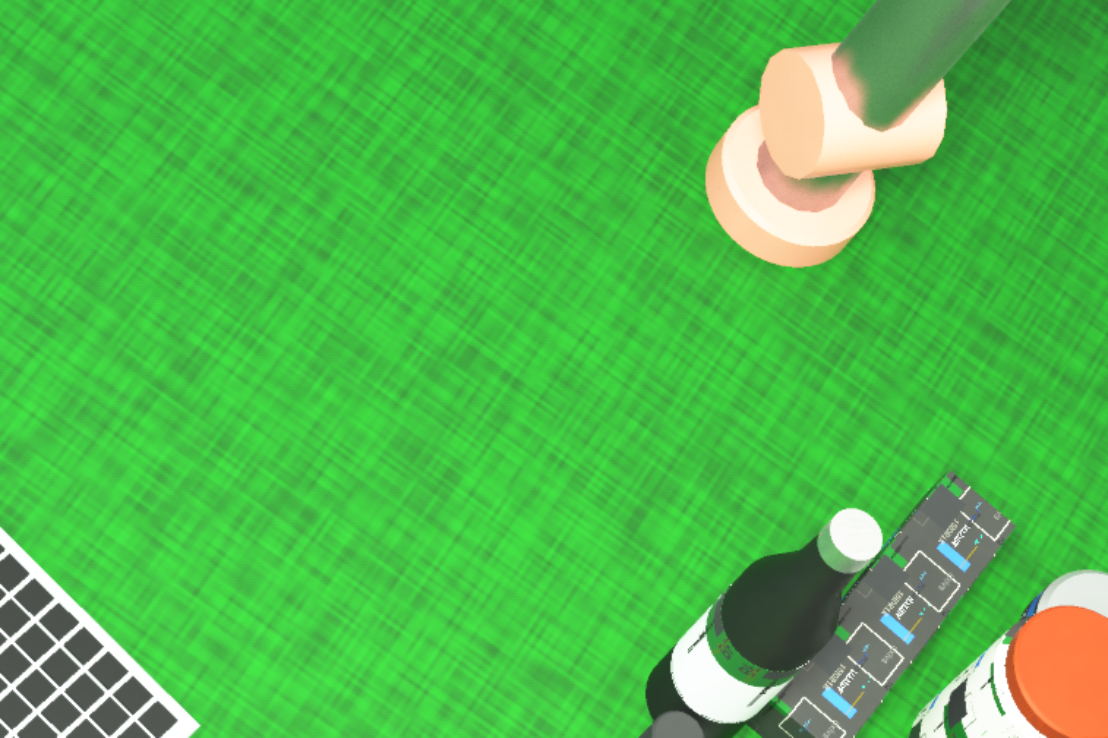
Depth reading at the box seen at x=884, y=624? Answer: 2.51 m
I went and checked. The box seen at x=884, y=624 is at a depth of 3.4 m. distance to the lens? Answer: 3.4 m
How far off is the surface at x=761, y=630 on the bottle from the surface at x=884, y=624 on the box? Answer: 0.24 m
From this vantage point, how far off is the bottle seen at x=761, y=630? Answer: 3.19 m
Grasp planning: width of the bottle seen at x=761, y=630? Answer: 0.08 m
